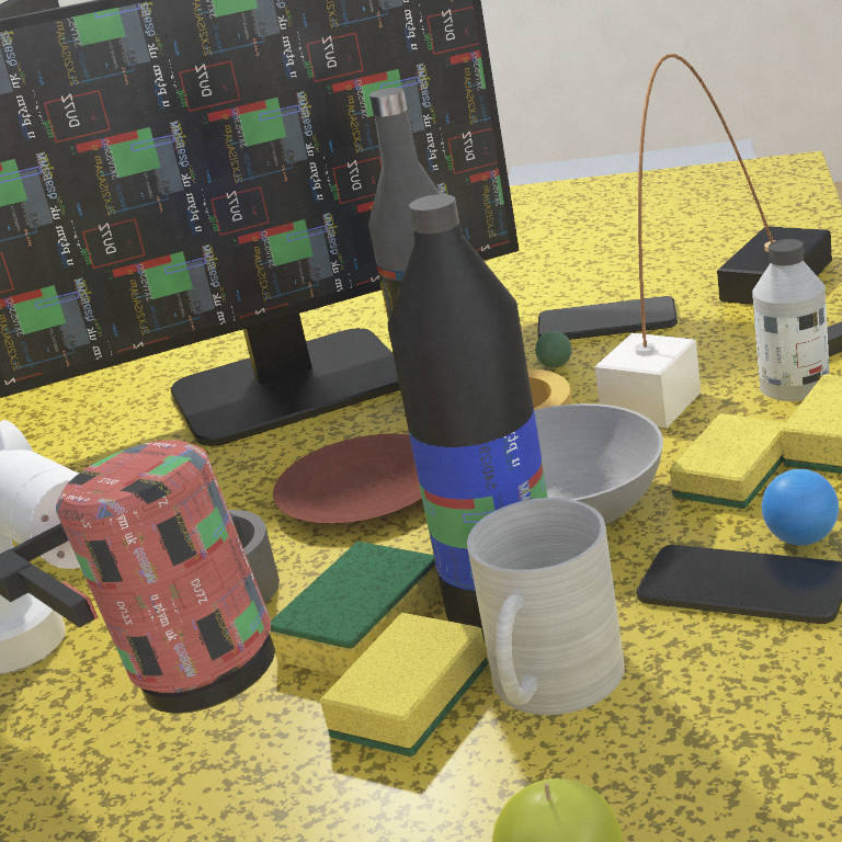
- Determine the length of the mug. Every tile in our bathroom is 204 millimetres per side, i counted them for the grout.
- close to 142 millimetres
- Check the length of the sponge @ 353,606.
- Around 123 millimetres long.
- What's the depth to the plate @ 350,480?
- That's 1266 millimetres.
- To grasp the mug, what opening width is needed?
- 87 millimetres
